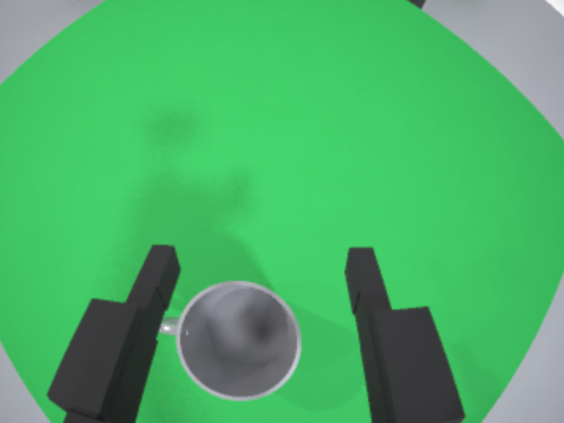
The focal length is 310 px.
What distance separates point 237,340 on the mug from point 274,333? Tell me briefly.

Around 39mm, point to point.

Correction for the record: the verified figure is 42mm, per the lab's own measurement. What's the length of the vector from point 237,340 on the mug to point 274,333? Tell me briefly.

Using the given value, 42mm.

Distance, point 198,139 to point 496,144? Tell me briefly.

Straight line: 479mm.

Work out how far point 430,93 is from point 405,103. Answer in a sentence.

It comes to 60mm.

